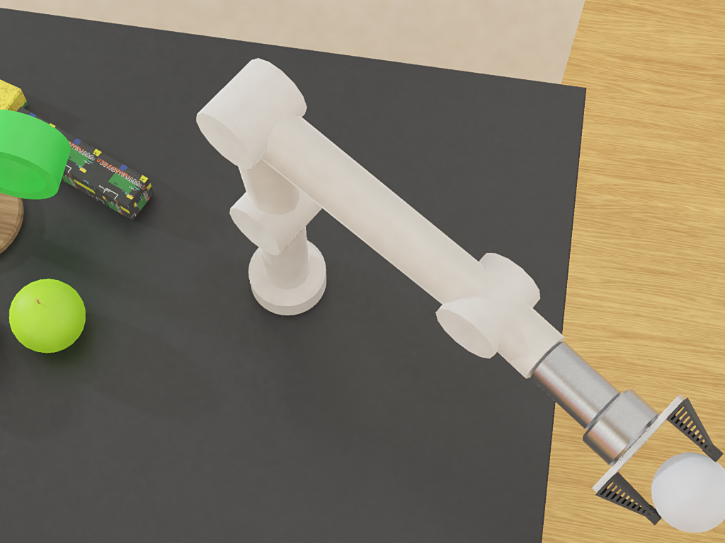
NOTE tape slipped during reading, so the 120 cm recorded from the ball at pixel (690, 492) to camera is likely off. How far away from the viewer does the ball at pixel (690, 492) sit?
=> about 95.2 cm
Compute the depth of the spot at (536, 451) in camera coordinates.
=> about 123.4 cm
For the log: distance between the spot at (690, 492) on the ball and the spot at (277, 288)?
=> about 50.8 cm
